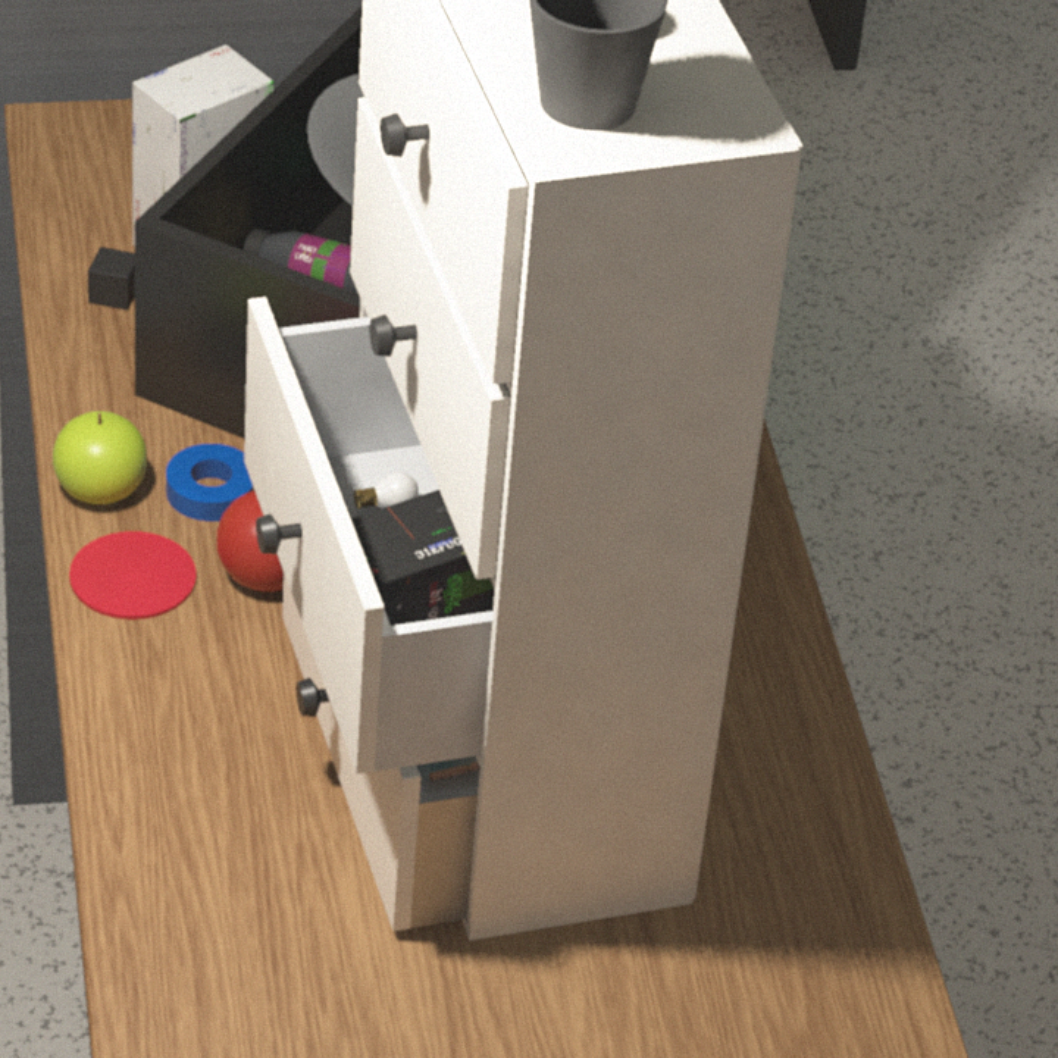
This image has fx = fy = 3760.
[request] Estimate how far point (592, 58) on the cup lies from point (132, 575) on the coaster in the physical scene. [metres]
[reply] 0.8
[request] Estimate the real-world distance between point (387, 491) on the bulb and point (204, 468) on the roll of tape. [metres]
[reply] 0.32
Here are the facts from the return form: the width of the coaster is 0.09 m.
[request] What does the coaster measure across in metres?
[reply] 0.09
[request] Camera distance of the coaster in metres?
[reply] 2.69
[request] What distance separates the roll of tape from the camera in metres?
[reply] 2.77
